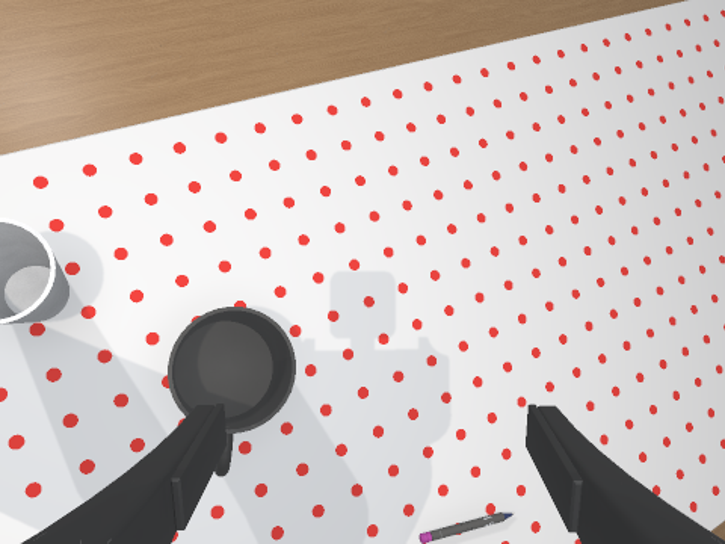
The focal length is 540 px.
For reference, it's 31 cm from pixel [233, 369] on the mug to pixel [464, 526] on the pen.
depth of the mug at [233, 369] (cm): 56
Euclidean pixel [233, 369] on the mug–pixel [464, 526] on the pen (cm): 31
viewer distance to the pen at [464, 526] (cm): 60
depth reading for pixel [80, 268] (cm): 53
